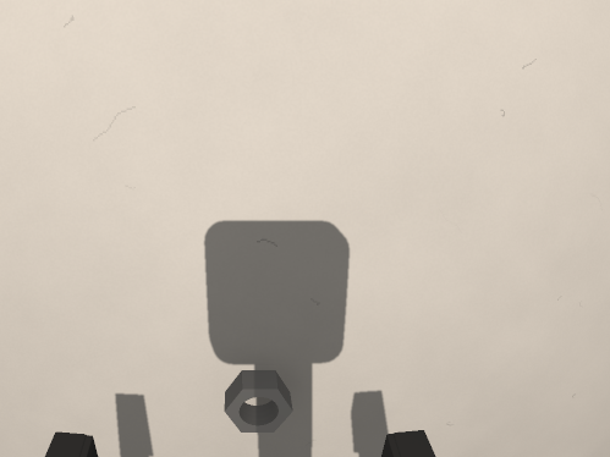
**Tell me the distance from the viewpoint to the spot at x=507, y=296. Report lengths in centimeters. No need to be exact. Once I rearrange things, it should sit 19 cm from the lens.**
~17 cm

